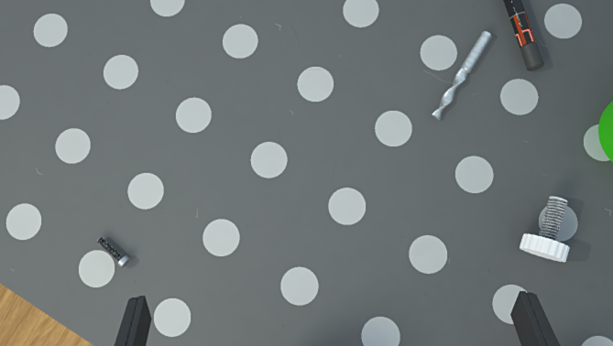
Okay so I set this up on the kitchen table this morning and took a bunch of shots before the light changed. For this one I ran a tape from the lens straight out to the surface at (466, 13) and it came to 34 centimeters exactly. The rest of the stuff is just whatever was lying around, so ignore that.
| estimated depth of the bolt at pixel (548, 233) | 30.6 centimeters. |
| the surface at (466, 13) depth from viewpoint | 34 centimeters. |
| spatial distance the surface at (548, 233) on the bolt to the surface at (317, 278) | 12.8 centimeters. |
